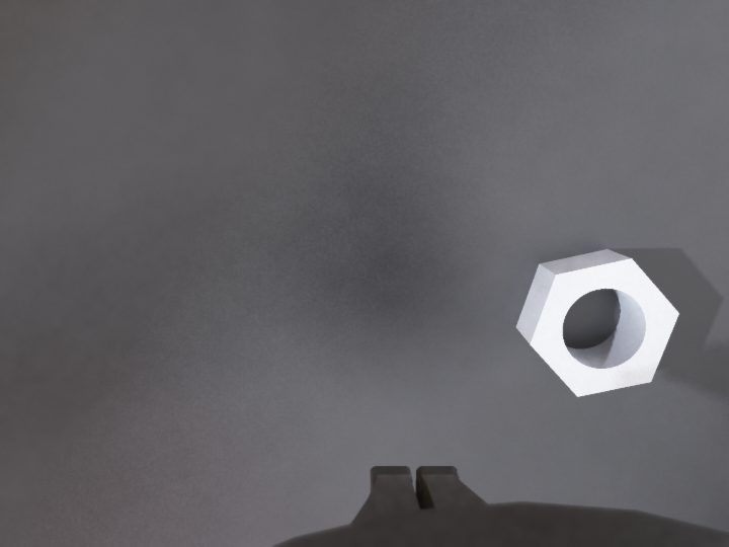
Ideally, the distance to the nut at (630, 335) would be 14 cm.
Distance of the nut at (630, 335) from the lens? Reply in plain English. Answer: Looks like 16.6 cm.
